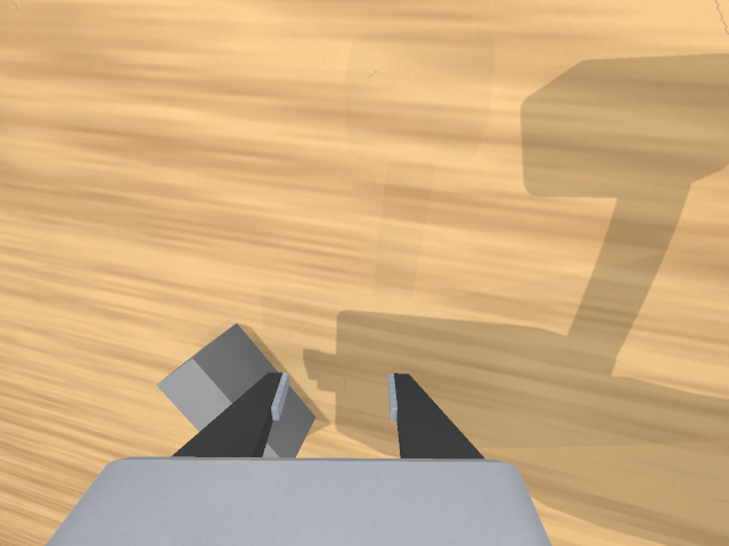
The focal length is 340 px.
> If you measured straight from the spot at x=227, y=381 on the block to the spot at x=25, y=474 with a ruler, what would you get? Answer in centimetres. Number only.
22.3
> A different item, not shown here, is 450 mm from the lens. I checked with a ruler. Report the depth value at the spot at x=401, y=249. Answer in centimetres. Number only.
11.6
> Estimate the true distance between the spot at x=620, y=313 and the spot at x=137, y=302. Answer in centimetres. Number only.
18.9
